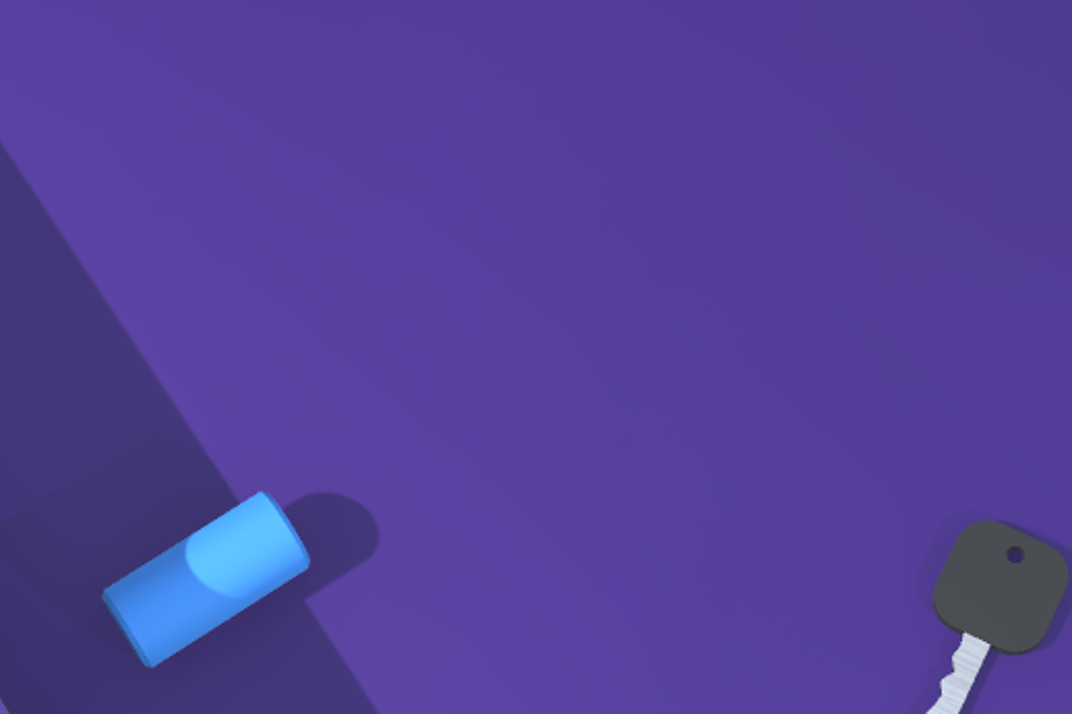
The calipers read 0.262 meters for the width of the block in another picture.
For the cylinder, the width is 0.019 meters.
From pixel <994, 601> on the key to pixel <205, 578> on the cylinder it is 0.171 meters.
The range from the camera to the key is 0.759 meters.
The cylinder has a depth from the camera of 0.742 meters.
